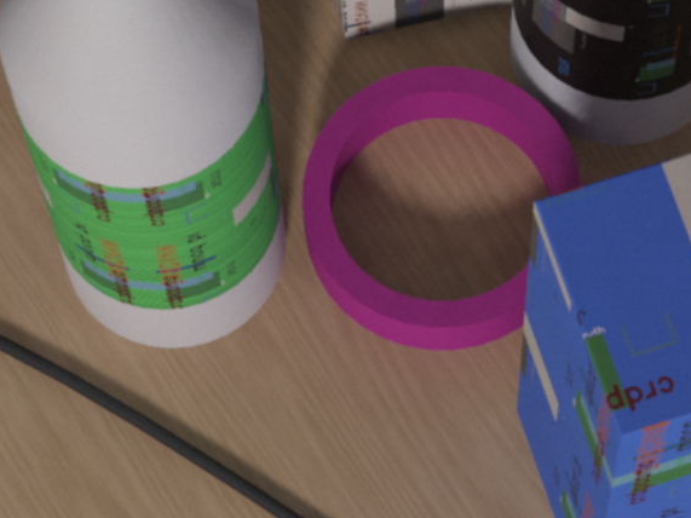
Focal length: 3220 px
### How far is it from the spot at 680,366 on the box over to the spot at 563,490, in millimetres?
155 mm.

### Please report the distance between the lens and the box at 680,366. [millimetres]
881 mm.

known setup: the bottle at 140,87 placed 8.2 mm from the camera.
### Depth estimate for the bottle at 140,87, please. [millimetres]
It looks closer to 905 mm, so I'd double-check that 8.2 mm.

